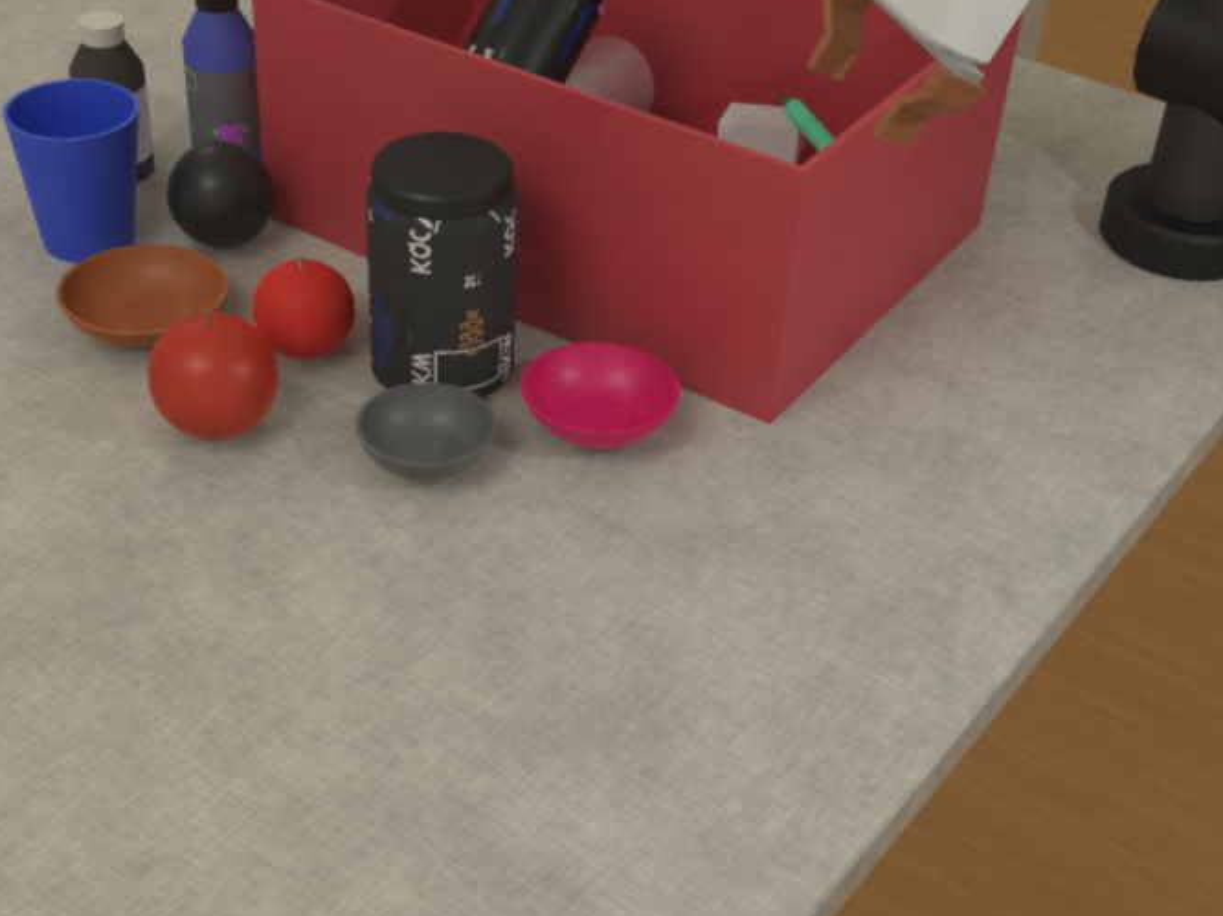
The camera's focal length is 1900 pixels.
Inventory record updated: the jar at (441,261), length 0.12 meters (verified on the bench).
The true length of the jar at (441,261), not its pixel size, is 0.12 meters.
